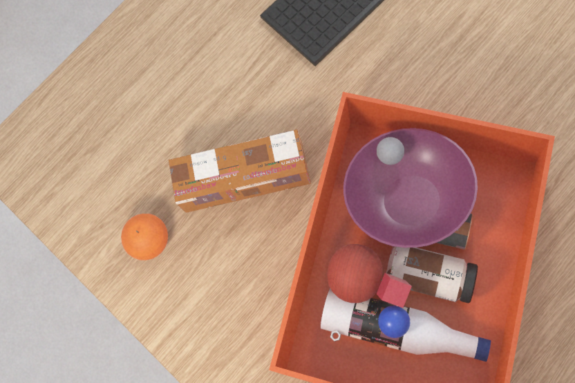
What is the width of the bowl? about 18.5 cm
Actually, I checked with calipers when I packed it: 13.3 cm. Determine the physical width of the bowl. 13.3 cm
